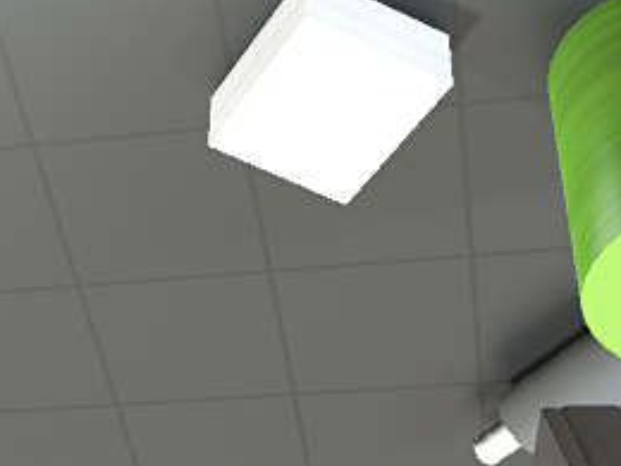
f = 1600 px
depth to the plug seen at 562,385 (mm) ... 267
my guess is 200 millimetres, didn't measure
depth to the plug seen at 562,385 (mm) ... 267
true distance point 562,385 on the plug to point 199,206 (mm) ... 66
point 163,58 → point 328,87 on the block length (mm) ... 27
